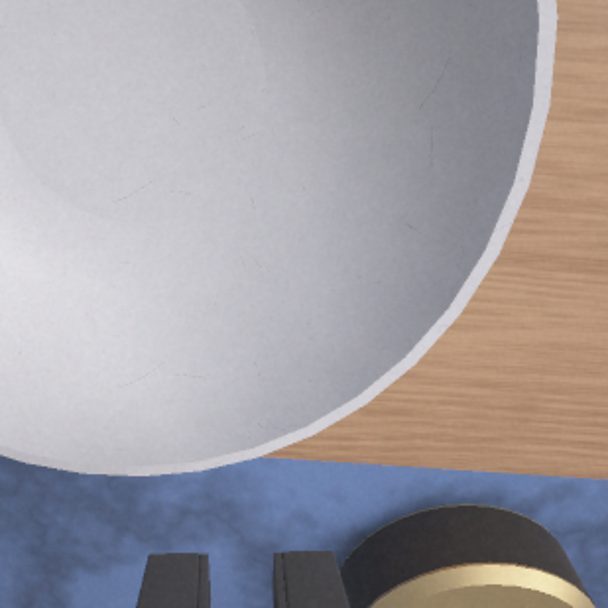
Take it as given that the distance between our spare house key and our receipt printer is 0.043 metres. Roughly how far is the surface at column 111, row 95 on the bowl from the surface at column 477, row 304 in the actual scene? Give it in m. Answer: 0.118 metres
